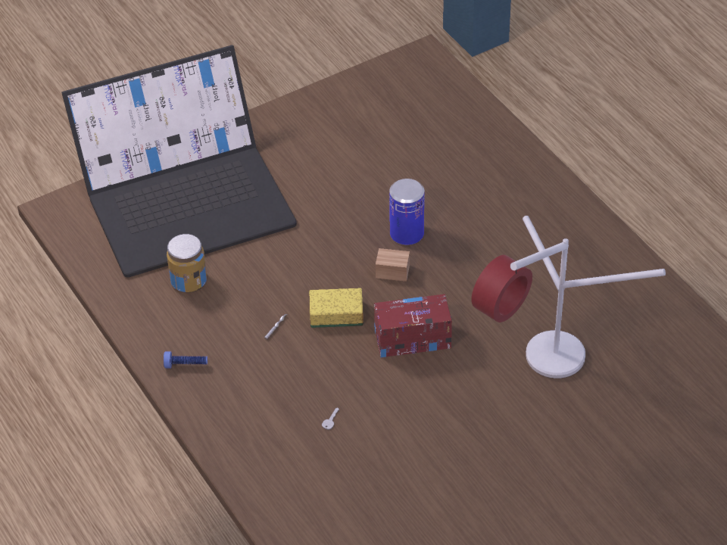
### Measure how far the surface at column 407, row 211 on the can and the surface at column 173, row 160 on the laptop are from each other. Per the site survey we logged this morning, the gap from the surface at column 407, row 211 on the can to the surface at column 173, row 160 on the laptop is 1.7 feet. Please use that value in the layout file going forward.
From what you told me, 1.7 feet.

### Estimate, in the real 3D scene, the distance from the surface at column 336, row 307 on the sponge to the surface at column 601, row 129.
6.1 feet

